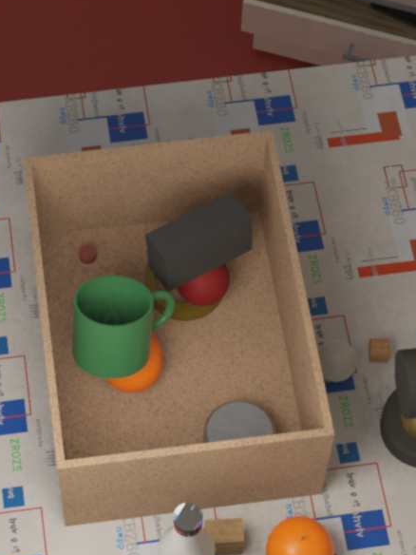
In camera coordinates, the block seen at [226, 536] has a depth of 1.84 meters.
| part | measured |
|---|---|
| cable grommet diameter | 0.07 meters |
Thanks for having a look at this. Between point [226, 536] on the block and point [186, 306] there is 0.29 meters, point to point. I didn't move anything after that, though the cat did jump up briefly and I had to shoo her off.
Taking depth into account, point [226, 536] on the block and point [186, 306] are 0.29 meters apart.
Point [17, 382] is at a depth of 1.88 meters.
